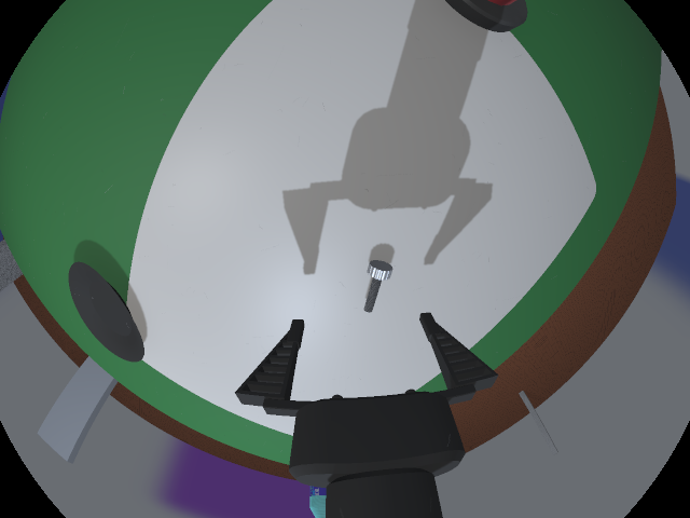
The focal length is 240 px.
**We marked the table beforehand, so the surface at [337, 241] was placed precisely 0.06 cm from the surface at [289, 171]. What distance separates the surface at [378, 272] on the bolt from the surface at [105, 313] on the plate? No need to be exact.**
Around 0.37 meters, point to point.

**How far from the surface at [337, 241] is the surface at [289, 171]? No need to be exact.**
I think there's been a mix-up: it looks like 0.06 meters, not 0.06 cm.

